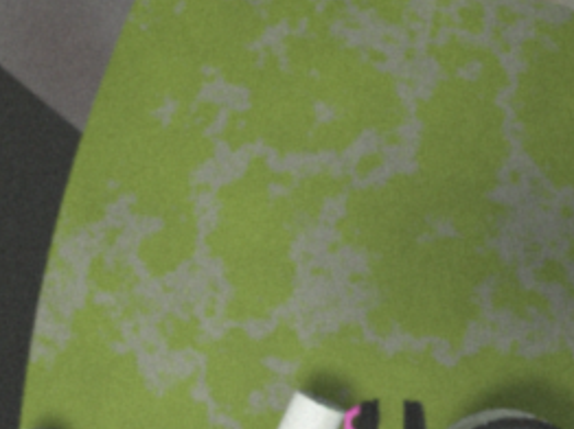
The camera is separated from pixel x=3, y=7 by 127.6 cm.
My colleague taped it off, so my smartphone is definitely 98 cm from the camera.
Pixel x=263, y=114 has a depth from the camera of 29 cm.
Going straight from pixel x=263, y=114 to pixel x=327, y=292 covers 10.4 cm.
